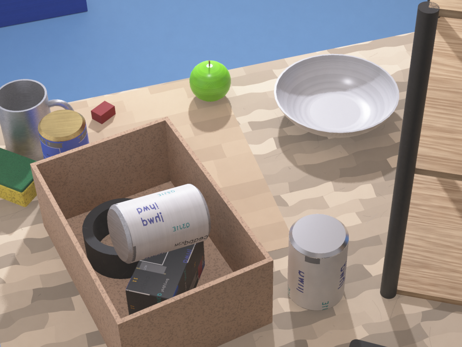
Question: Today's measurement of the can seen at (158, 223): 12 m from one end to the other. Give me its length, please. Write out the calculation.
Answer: 12 m can't be right, so I'll go by the picture.
Depth ≈ 119.6 cm
Edge pixels: (110, 237), (208, 209)
Size in the image = sqrt((208 - 110)^2 + (237 - 209)^2) = 102 px
Focal length ≈ 980 px
Physical size = depth * size in the image / focal length = 119.6 * 102 / 980 = 12.4 cm
